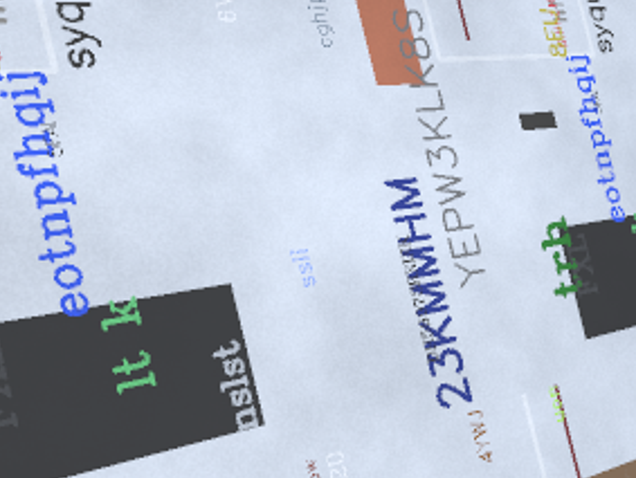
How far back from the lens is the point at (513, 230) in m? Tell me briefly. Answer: It's about 0.235 m away.
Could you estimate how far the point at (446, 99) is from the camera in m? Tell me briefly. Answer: I'd say 0.239 m.
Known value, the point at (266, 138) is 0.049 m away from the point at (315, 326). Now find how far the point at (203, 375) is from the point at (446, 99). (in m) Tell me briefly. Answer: Straight line: 0.103 m.
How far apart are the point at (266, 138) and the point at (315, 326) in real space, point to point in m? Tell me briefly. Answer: I get 0.049 m.
